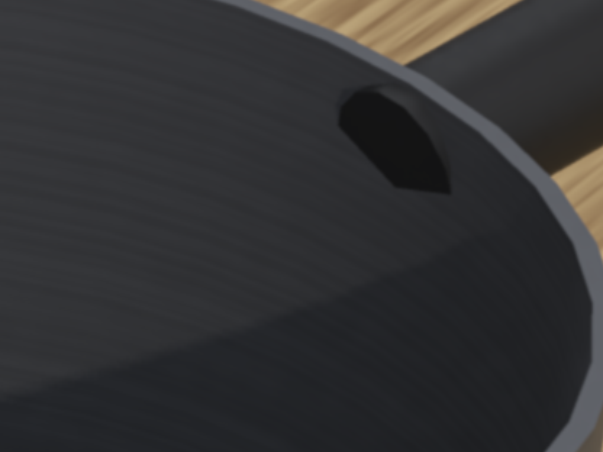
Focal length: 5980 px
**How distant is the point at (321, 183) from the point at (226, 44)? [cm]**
2.2 cm

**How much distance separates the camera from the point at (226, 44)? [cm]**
77.6 cm

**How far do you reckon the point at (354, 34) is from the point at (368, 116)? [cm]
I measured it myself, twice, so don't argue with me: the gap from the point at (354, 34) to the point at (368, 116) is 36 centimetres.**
36 cm

